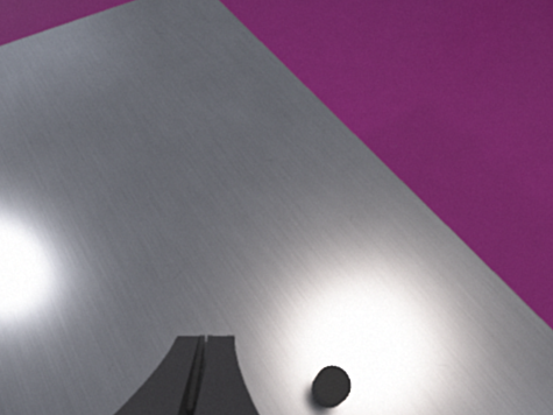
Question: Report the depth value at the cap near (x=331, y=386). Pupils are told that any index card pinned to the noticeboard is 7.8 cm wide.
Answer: The camera is separated from the cap near (x=331, y=386) by 31.6 cm.

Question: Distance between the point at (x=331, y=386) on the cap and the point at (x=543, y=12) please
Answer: Straight-line distance, the point at (x=331, y=386) on the cap to the point at (x=543, y=12): 203.2 cm.

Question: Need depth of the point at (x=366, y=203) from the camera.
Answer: The distance between the lens and the point at (x=366, y=203) is 43.3 cm.

